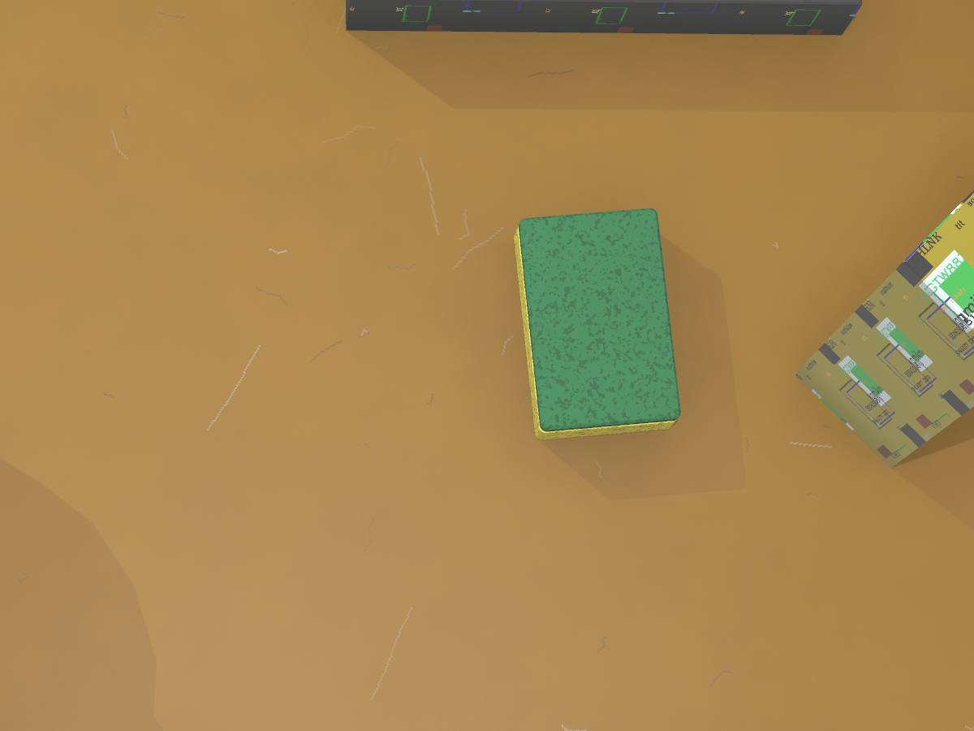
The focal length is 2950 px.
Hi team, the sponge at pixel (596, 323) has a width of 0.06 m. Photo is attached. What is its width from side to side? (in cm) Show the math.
Actual span ~ 6.0 cm (as stated)
There's nothing to calculate: the width is 6.0 cm.
